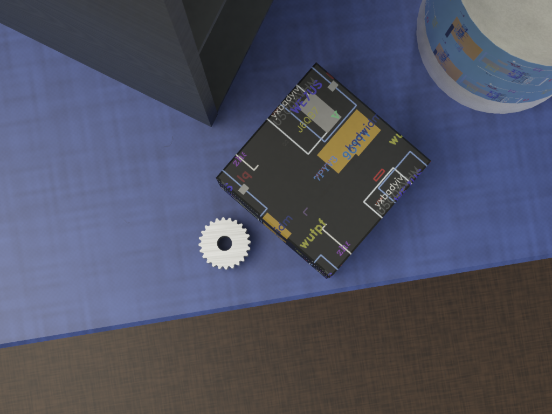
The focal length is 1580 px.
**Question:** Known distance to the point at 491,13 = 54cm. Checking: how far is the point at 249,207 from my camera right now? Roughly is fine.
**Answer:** It's 66cm away.

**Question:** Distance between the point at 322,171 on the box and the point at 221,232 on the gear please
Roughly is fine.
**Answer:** It comes to 7cm.

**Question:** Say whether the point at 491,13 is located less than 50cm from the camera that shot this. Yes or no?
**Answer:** No.

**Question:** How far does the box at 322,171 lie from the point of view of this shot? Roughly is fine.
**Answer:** The camera is 66cm from the box at 322,171.

